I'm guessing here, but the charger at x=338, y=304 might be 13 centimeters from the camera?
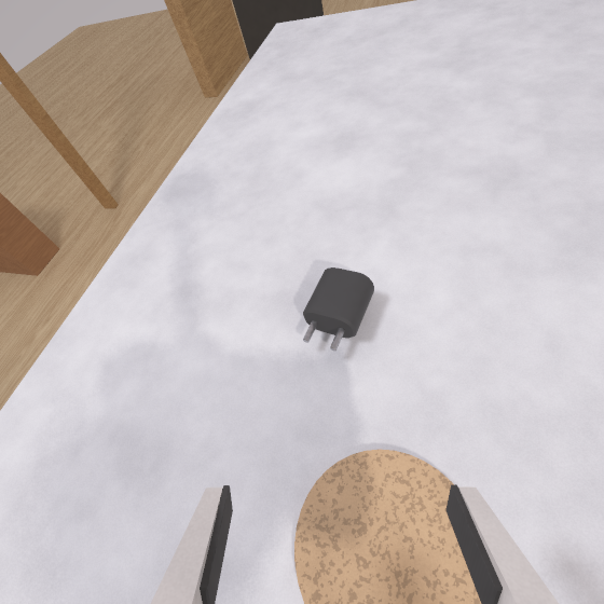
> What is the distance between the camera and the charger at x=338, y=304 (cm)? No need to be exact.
23 centimeters
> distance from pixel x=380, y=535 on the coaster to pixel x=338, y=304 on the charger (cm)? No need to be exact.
12 centimeters
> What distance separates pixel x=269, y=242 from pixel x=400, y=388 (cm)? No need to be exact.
17 centimeters
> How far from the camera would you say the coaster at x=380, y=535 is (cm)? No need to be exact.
17 centimeters
